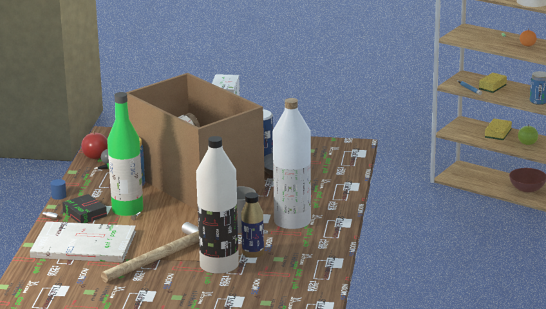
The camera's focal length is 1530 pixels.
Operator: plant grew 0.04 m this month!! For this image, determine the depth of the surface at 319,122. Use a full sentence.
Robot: The surface at 319,122 is at a depth of 6.31 m.
